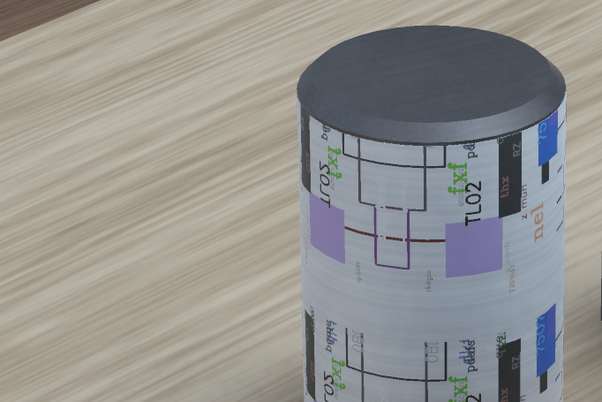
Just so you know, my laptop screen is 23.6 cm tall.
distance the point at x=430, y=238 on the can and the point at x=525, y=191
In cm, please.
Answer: 2.9 cm.
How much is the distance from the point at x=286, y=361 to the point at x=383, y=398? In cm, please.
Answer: 8.3 cm.
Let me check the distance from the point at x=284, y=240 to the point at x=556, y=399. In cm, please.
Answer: 15.5 cm.
